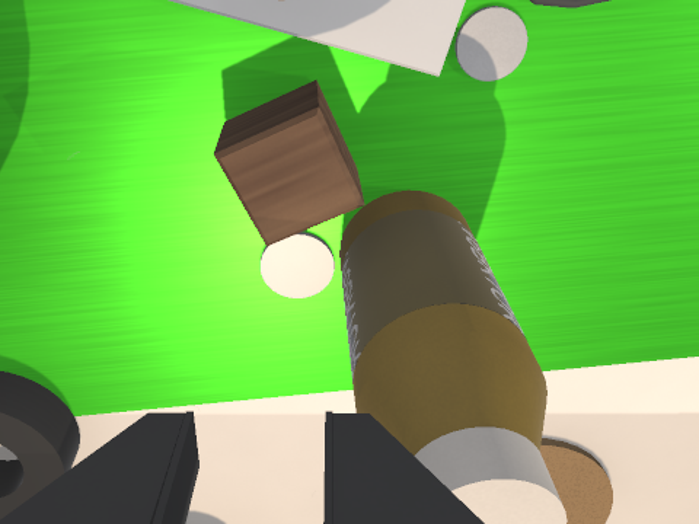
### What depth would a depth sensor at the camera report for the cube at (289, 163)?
6.6 in

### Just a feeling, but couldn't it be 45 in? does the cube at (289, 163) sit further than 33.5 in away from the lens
no

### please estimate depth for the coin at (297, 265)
8.5 in

